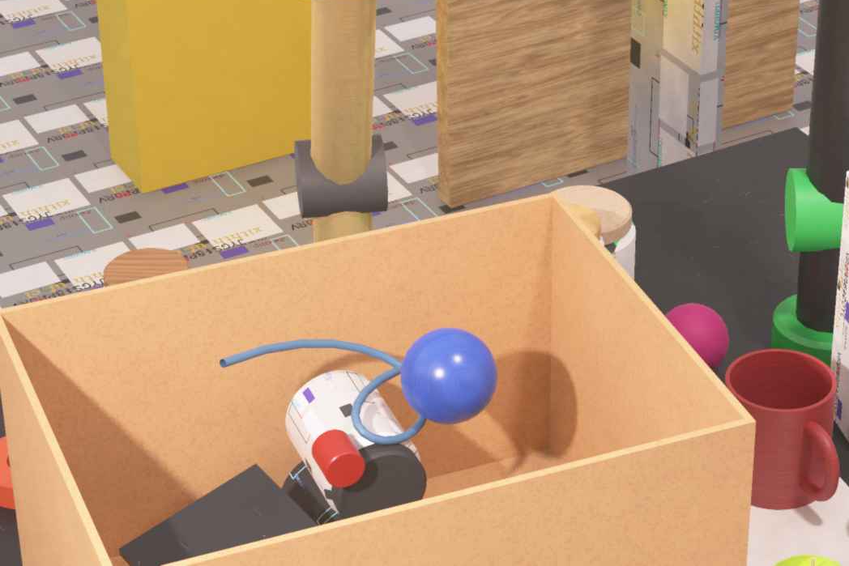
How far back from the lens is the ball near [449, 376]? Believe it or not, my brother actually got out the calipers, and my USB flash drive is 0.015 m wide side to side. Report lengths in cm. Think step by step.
Actual span ≈ 6.2 cm
Edge pixels: (406, 397), (491, 354)
Span in the image = sqrt((491 - 406)^2 + (397 - 354)^2) = 95 px
Focal length ≈ 2460 px
Depth = focal length * actual span / span in the image = 2460 * 6.2 / 95 = 160.5 cm
